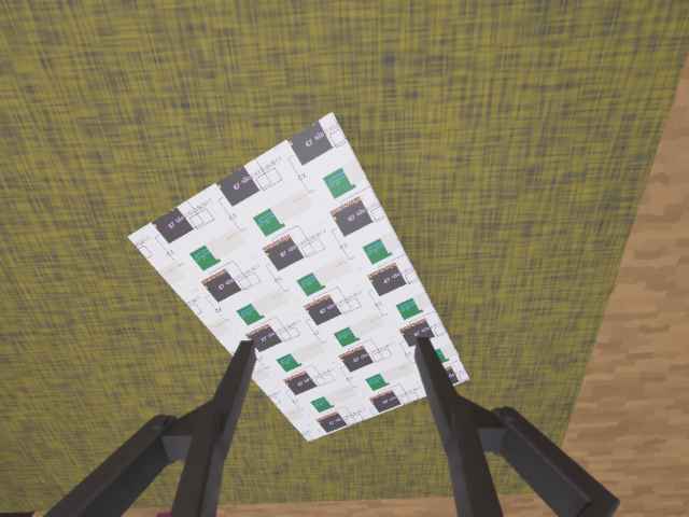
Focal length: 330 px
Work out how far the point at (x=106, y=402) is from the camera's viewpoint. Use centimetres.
Roughly 34.8 cm
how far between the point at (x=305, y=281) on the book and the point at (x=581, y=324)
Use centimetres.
Roughly 26.1 cm
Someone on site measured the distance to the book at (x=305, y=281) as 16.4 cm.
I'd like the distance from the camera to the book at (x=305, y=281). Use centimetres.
16.4 cm
